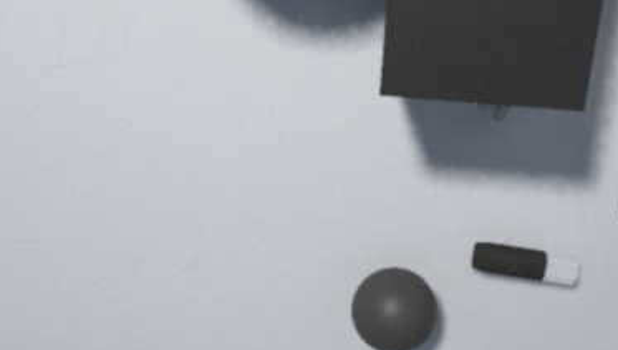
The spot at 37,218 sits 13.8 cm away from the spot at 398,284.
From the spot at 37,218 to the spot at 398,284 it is 13.8 cm.
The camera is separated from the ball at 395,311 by 27.9 cm.
